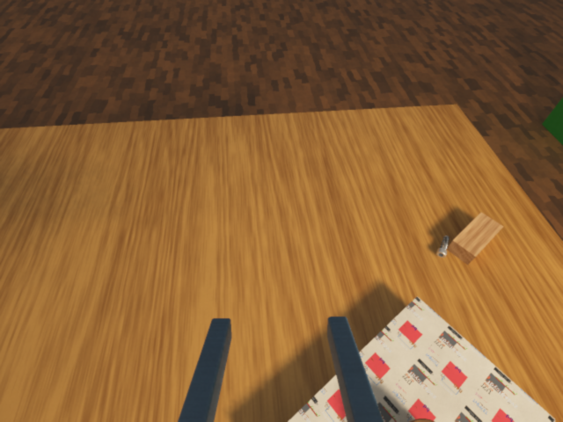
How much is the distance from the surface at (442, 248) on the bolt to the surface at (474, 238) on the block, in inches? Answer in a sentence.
The Euclidean distance from the surface at (442, 248) on the bolt to the surface at (474, 238) on the block measures 1.8 inches.
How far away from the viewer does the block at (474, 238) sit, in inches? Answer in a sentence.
The z-distance from the camera to the block at (474, 238) is 17.6 inches.
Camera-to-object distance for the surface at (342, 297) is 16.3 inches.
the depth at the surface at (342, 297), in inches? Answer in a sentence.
Along the camera's viewing axis, the surface at (342, 297) is 16.3 inches out.
